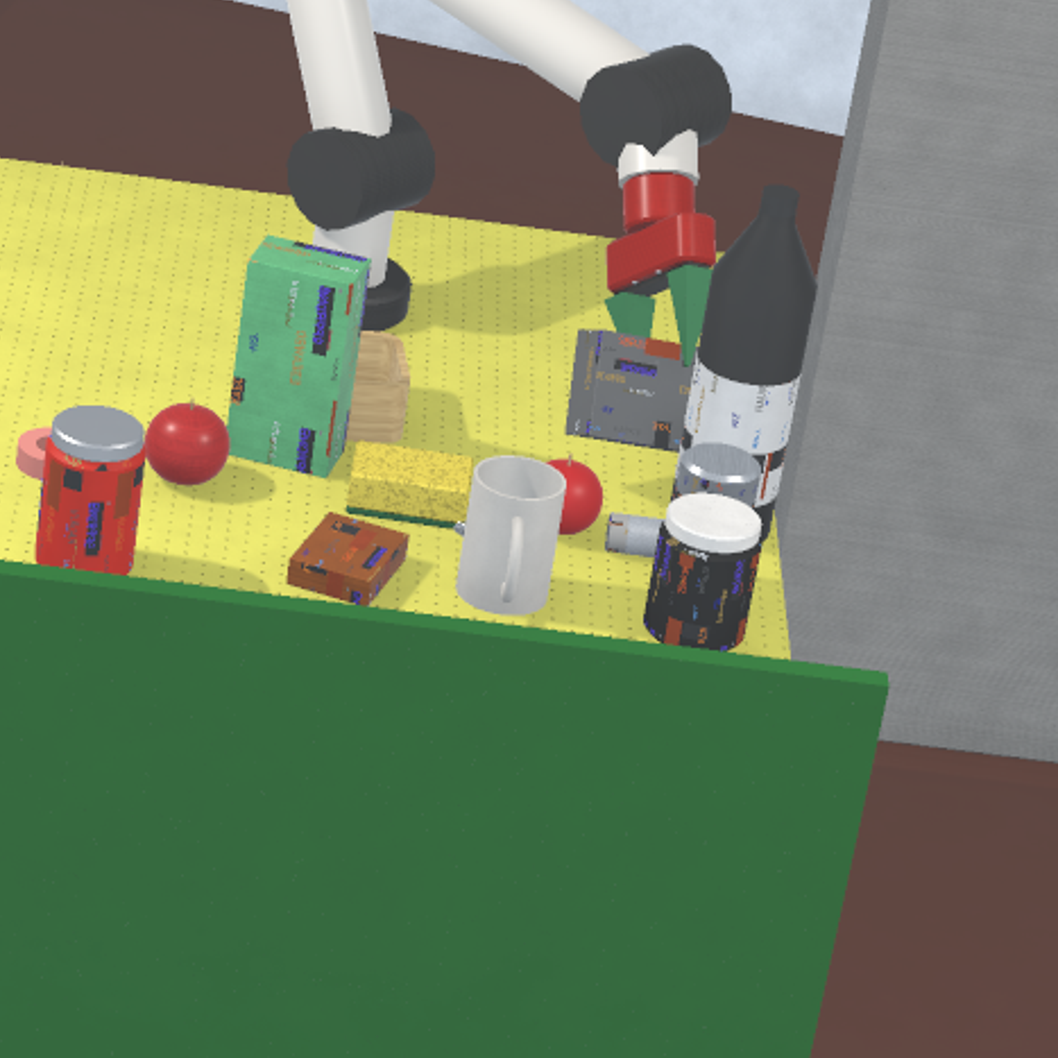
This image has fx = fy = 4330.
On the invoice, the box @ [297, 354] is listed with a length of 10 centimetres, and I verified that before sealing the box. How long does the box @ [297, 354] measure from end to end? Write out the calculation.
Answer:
Real size = 10.0 cm (from the question)
No estimate is needed, so the answer is 10.0 cm.
